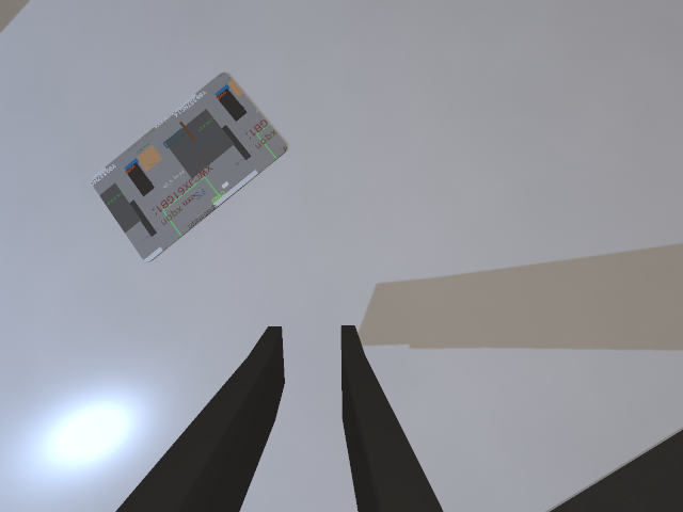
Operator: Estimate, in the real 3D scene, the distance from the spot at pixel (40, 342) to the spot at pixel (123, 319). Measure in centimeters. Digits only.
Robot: 4.3
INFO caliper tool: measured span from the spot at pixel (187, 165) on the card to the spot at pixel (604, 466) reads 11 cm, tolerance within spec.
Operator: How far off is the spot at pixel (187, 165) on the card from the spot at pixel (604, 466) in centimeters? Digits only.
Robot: 11
